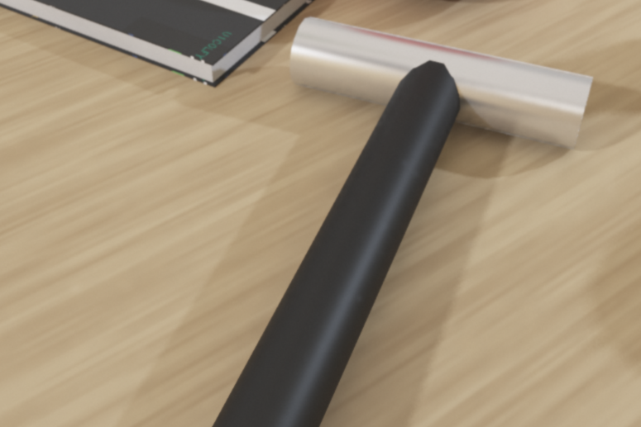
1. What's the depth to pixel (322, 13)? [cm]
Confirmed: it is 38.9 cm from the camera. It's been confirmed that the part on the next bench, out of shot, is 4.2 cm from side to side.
38.9 cm
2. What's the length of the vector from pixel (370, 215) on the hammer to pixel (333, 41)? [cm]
9.4 cm
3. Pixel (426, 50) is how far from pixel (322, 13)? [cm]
8.2 cm
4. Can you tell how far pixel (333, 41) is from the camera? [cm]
32.9 cm
